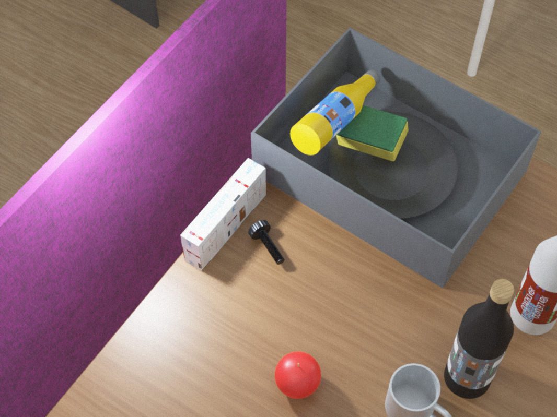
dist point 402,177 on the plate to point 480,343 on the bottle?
about 1.5 ft
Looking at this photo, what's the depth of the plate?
about 5.9 ft
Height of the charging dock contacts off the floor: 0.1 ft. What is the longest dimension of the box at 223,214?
about 0.7 ft
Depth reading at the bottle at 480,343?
about 4.7 ft
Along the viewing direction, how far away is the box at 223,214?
about 5.4 ft
